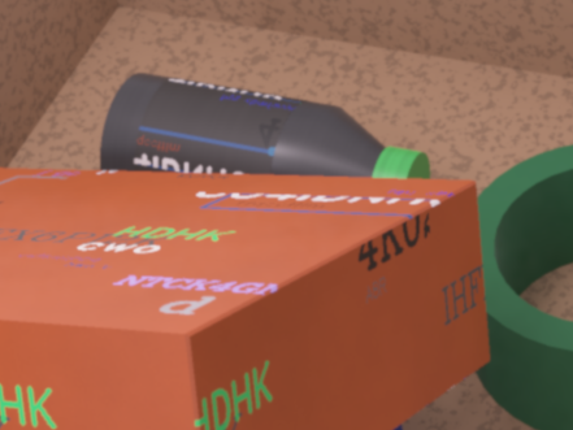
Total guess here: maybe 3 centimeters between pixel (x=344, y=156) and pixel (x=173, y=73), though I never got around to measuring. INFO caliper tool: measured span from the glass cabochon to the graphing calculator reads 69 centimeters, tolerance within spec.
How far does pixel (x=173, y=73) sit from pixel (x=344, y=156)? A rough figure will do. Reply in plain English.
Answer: Around 14 centimeters, point to point.
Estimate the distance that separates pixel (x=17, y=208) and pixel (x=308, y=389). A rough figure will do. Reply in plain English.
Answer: Estimated: 15 centimeters.
